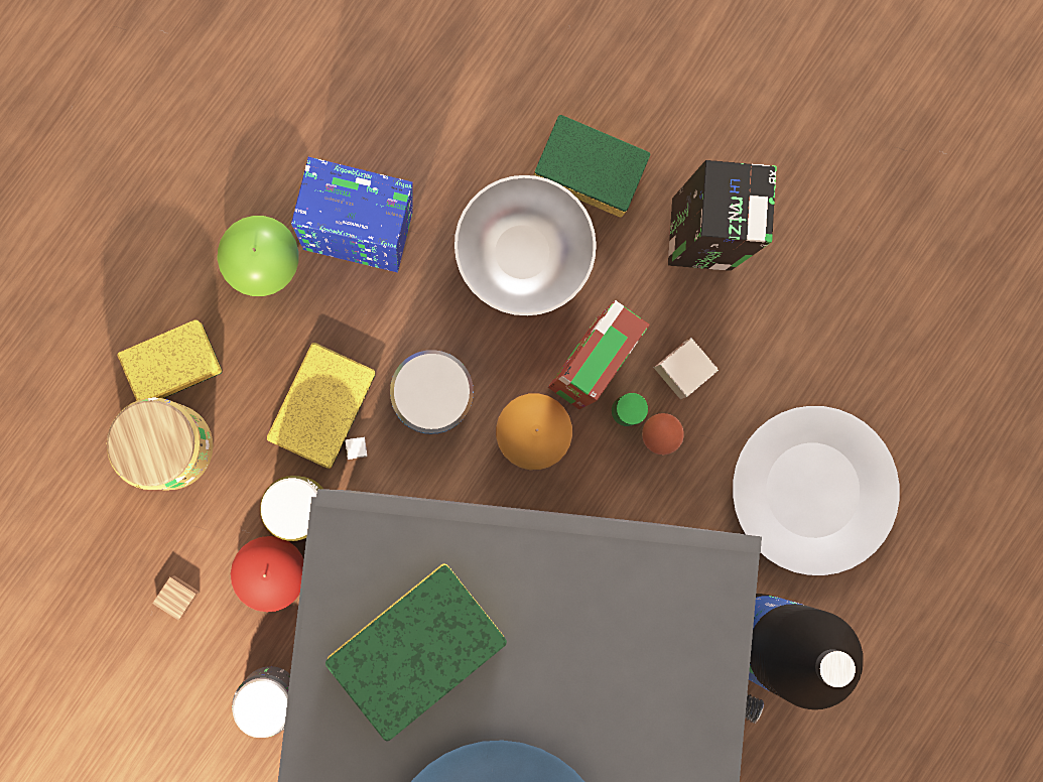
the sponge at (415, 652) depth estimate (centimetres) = 110
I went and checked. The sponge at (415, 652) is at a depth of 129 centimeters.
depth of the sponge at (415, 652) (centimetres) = 129
